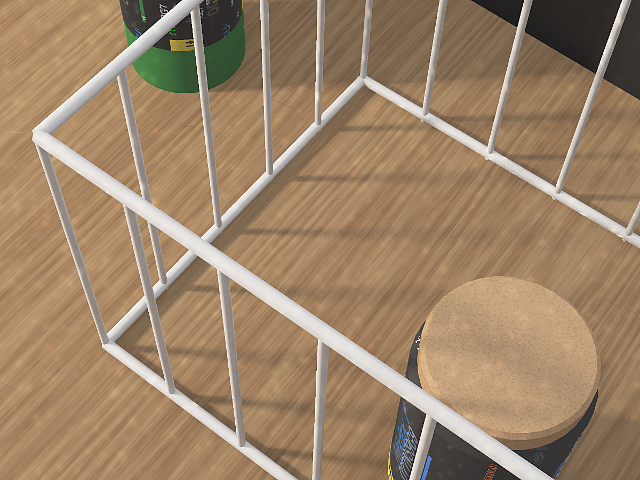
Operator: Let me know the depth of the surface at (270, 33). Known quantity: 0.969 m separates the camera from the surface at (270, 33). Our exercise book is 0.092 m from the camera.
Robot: 0.969 m
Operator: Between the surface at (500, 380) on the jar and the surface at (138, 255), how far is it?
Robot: approx. 0.211 m
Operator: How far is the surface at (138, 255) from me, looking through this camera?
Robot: approx. 0.611 m
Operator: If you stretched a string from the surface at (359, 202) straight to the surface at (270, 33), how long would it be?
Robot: approx. 0.196 m
